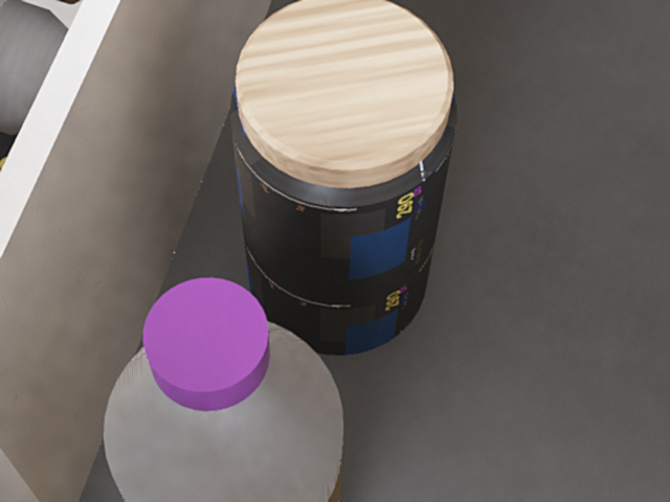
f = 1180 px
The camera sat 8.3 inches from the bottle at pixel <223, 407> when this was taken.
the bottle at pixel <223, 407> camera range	8.3 inches.
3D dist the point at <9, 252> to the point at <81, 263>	1.9 inches.
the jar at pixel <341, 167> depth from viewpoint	10.8 inches.
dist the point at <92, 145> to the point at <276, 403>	3.7 inches.
